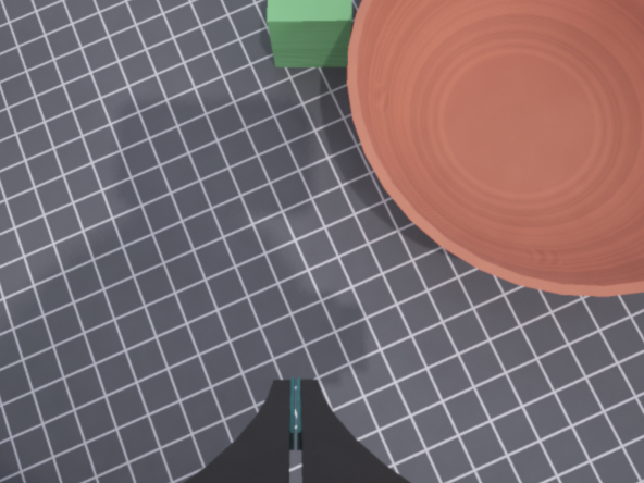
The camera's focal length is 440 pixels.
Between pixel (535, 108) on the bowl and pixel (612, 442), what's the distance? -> 12.8 cm
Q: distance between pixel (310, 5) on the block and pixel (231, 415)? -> 15.3 cm
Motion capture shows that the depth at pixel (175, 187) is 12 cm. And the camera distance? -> 12 cm
